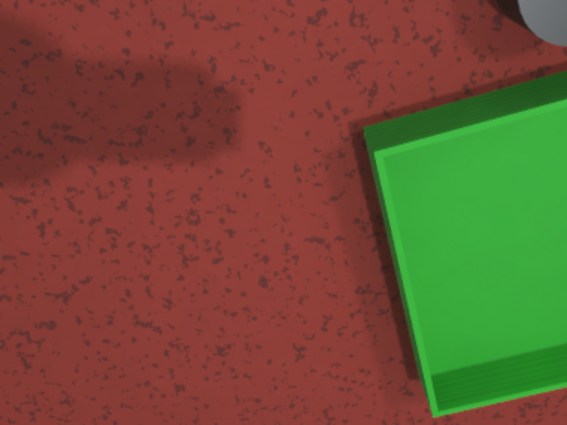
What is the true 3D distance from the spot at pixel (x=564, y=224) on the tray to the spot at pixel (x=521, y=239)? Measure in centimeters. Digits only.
1.7
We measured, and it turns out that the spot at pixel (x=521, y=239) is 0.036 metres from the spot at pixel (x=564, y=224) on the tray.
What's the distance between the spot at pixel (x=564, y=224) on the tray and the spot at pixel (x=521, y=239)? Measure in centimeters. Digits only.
3.6
